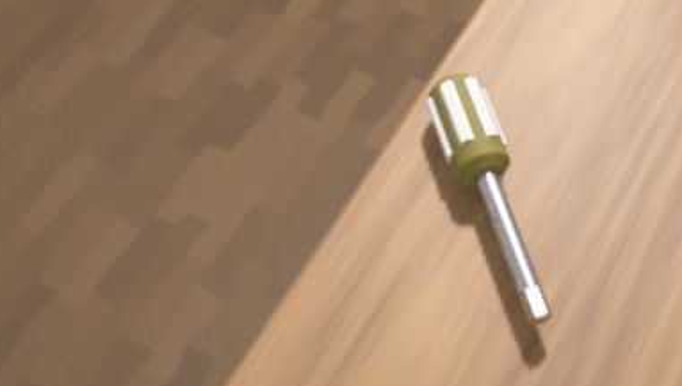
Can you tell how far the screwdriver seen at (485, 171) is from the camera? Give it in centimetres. 34 cm
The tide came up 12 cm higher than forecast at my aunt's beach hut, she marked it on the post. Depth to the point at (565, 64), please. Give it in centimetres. 37 cm
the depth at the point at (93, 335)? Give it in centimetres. 105 cm
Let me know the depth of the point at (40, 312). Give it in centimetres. 107 cm
